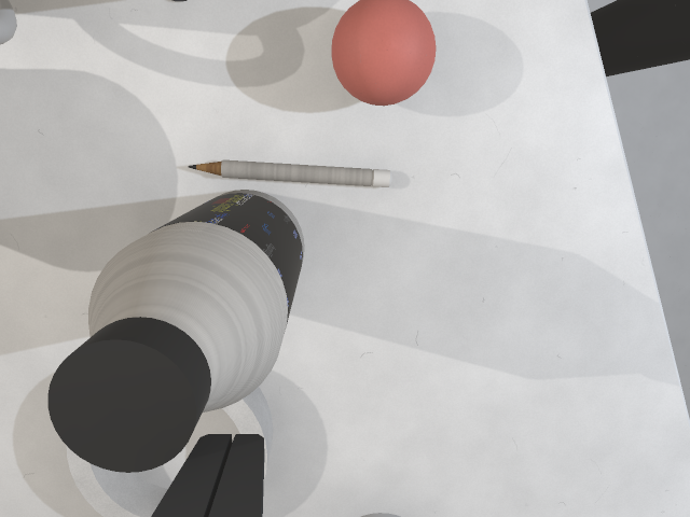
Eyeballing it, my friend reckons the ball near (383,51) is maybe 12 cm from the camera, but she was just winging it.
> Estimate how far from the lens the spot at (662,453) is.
28.6 cm
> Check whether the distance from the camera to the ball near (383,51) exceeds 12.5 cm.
yes
